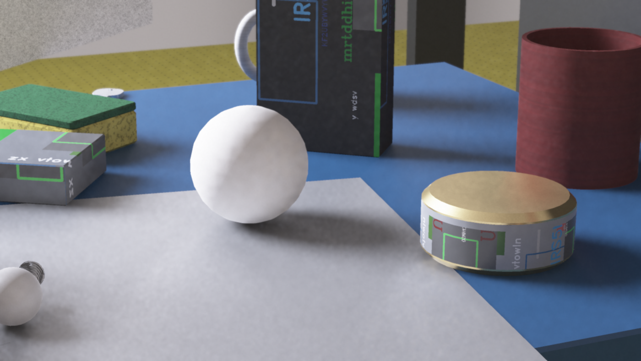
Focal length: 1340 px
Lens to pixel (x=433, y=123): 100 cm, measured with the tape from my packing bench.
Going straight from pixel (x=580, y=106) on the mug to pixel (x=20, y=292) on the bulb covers 37.9 cm.
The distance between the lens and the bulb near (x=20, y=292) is 62.2 cm.
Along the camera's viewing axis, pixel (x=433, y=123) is 100 cm out.
